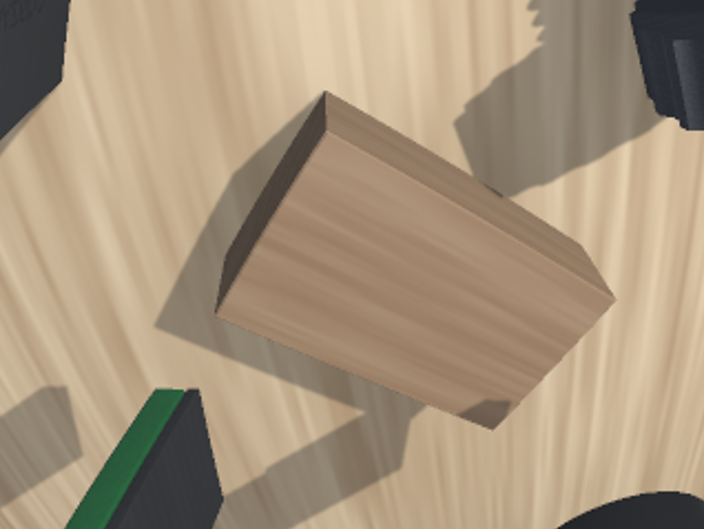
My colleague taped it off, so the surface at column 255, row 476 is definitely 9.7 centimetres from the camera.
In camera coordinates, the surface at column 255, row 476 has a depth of 9.7 centimetres.
